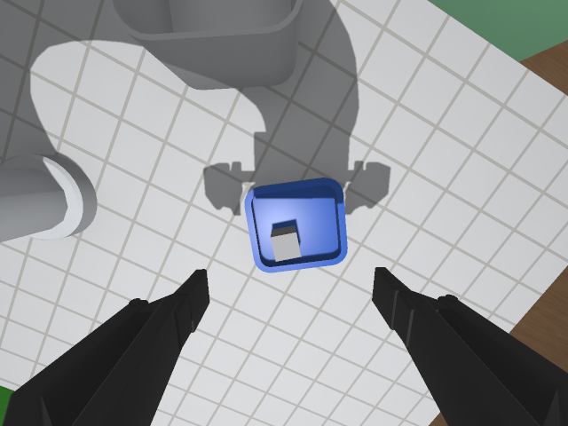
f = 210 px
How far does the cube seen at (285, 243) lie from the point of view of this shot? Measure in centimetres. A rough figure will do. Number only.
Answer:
21
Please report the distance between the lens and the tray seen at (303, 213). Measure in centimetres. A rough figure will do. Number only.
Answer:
23
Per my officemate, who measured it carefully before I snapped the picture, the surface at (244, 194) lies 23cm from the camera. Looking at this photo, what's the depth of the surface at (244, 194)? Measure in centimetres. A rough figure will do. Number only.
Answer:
23
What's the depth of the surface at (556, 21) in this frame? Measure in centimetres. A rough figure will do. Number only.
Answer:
38
